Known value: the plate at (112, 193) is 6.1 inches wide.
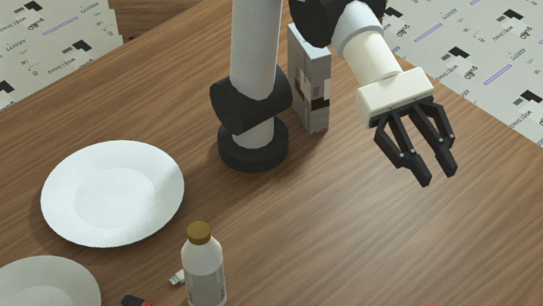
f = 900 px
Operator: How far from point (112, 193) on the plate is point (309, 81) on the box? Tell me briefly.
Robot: 10 inches
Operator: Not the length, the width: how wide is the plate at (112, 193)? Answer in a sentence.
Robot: I'll go with the given 6.1 inches.
